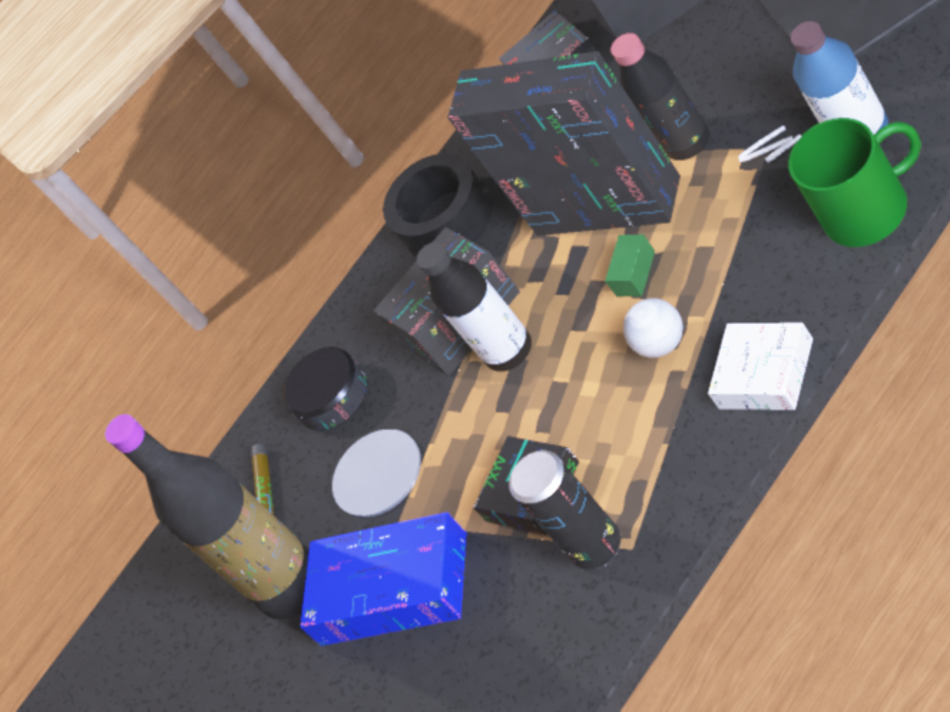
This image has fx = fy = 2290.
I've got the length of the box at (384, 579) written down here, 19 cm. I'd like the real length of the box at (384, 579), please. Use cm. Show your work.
Real size: about 19.0 cm (from the question)
Answer: 19.0 cm
